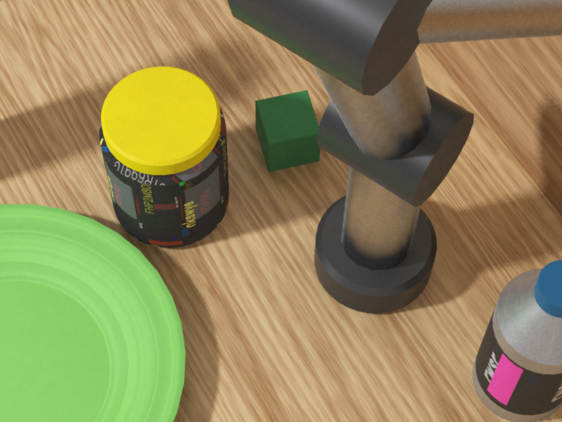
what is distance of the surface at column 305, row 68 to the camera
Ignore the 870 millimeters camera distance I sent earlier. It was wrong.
952 millimeters
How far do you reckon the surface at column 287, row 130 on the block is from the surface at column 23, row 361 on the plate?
238 millimeters
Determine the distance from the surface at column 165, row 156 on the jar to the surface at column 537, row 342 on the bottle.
250 millimeters
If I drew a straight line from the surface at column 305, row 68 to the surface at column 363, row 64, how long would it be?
458 millimeters
